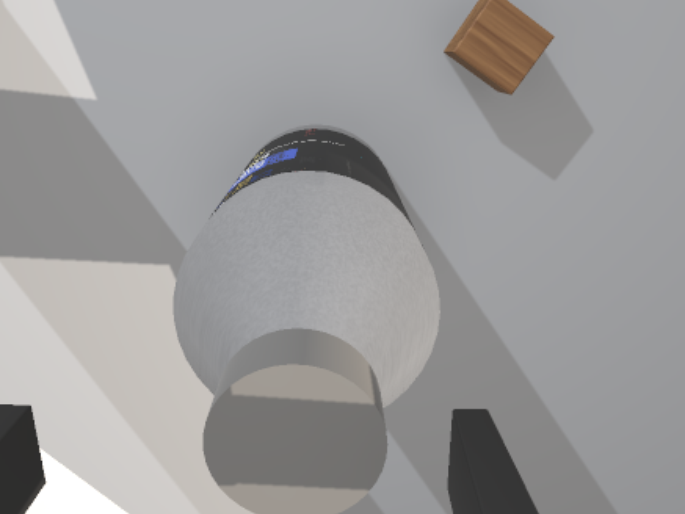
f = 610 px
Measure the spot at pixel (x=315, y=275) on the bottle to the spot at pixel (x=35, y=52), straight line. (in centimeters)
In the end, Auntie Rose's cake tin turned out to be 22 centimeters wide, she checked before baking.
18.7 centimeters
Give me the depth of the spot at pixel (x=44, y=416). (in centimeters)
29.3 centimeters
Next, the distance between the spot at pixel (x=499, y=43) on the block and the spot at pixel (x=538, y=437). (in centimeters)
18.7 centimeters
